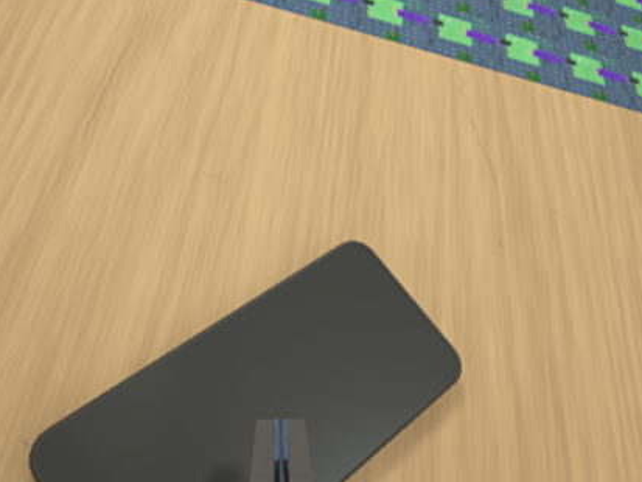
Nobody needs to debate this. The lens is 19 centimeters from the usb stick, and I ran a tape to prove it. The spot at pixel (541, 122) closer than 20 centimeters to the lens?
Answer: No
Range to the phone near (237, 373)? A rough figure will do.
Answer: 19 centimeters
